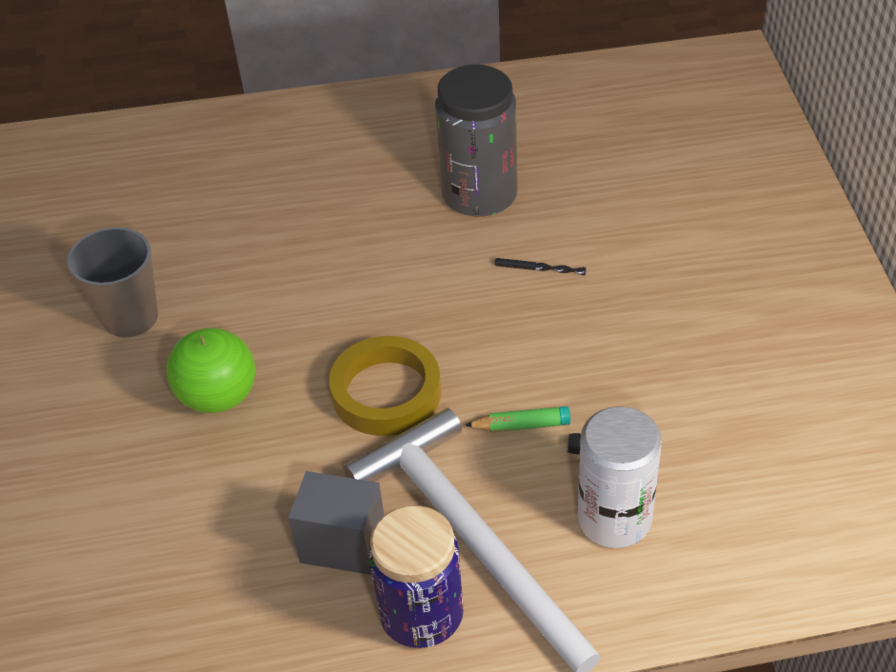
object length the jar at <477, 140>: 15.4cm.
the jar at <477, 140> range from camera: 135cm.
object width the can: 6.3cm.
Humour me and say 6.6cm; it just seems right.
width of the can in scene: 6.3cm.
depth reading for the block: 111.5cm.
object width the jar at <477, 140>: 7.8cm.
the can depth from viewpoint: 109.7cm.
